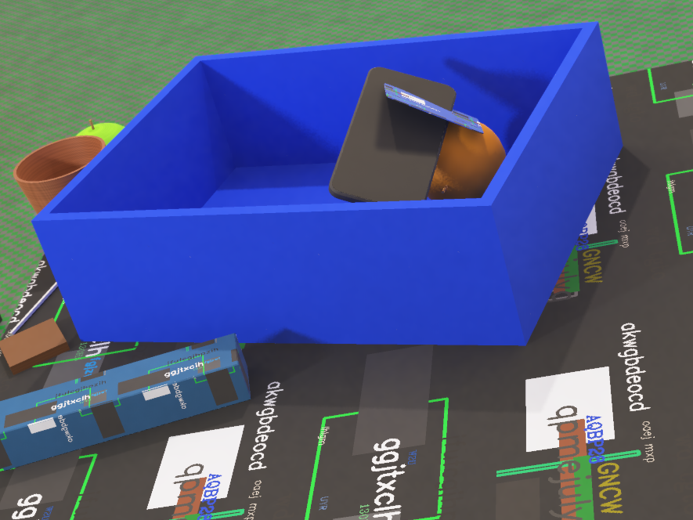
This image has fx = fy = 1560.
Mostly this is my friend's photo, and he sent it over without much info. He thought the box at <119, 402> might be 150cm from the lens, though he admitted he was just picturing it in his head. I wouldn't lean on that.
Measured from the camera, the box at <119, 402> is 117cm away.
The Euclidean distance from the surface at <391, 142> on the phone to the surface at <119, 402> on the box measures 31cm.
